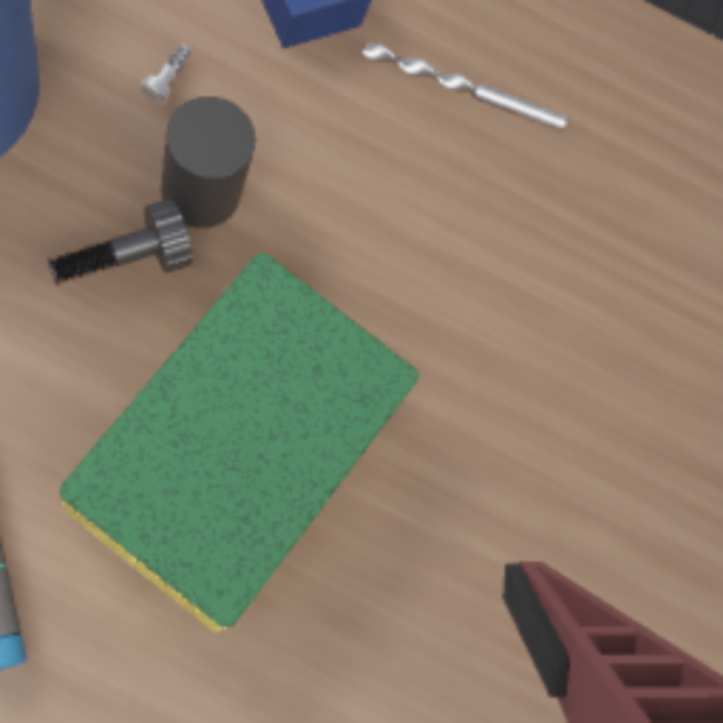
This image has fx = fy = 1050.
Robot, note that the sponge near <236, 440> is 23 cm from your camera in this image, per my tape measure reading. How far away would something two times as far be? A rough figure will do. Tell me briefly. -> That comes to 46 cm.
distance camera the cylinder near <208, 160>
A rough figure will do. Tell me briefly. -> It's 24 cm away.
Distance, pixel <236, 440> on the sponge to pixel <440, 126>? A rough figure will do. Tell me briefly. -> Straight line: 11 cm.
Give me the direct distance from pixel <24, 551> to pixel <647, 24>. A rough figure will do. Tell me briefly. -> I get 23 cm.
